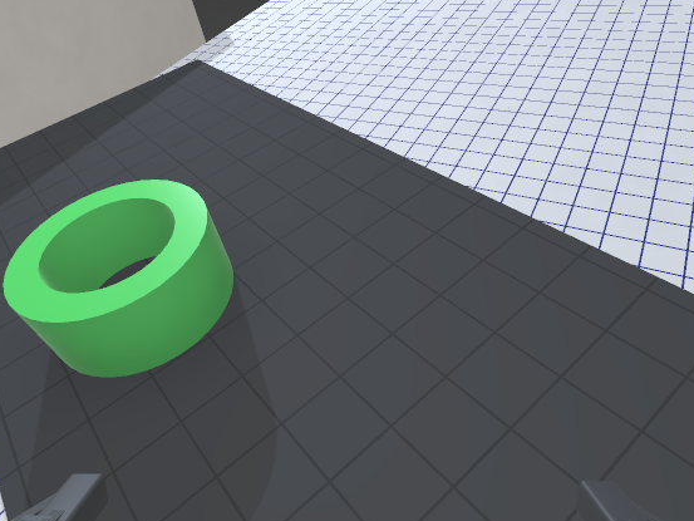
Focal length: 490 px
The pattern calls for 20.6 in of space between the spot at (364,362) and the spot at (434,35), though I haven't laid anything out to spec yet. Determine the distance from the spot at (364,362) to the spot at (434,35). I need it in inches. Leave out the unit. 15.9
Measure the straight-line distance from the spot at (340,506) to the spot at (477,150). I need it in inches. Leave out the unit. 10.4
